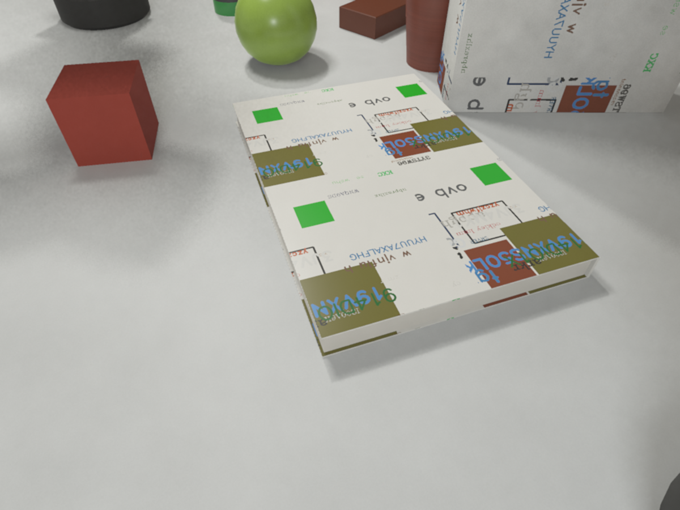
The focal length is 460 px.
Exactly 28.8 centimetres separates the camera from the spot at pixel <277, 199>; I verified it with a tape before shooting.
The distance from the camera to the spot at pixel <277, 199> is 28.8 centimetres.
